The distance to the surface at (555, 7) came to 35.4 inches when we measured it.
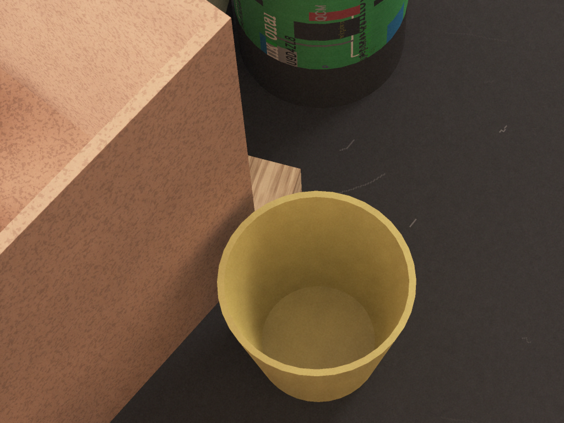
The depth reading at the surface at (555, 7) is 35.4 inches.
